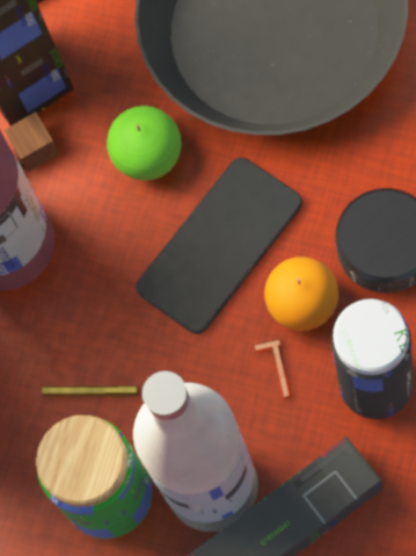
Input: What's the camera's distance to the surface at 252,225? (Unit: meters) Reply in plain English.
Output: Roughly 1.63 m from the viewpoint.
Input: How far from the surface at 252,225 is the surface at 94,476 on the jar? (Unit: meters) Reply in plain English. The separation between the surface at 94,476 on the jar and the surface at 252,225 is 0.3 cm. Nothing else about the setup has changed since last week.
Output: I think there's been a mix-up: it looks like 0.3 m, not 0.3 cm.
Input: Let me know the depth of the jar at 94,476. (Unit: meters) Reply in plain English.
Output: 1.44 m or so.
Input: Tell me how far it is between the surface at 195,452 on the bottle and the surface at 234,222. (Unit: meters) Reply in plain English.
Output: approx 0.33 m
